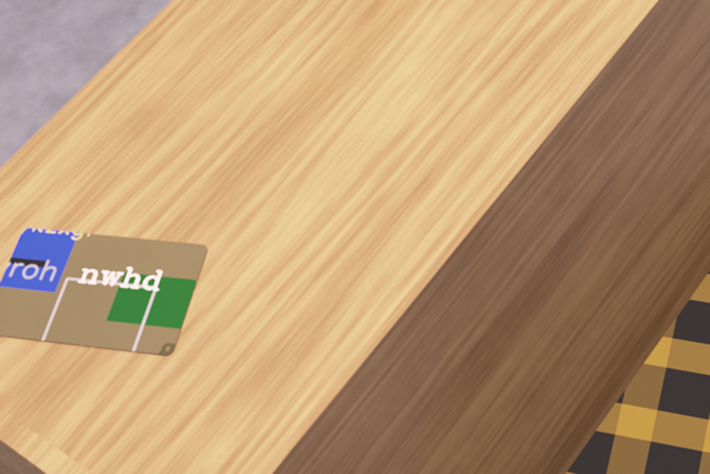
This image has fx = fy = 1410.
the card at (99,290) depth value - 58.5 cm.
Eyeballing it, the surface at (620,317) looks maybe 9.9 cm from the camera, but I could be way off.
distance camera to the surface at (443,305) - 58.4 cm.
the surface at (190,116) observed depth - 63.4 cm.
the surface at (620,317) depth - 78.7 cm.
